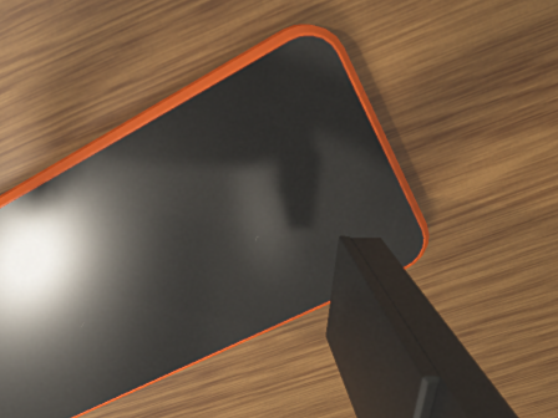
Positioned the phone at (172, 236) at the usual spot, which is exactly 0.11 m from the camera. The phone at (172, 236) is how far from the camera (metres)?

0.11 meters

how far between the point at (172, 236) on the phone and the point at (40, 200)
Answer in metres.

0.031 meters

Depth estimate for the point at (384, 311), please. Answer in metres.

0.069 meters

